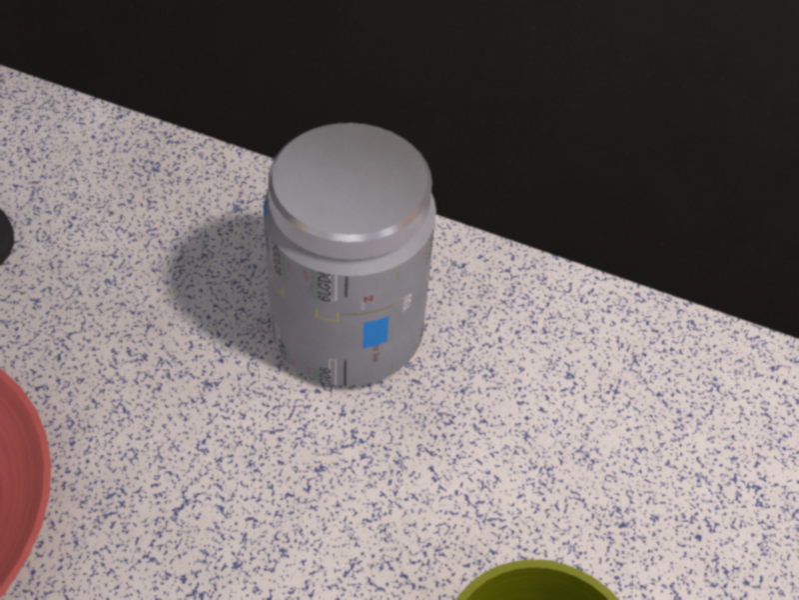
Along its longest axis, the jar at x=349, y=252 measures 12.1 cm.
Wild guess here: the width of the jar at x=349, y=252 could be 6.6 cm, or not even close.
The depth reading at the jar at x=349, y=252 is 45.2 cm.
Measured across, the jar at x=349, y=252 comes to 7.1 cm.
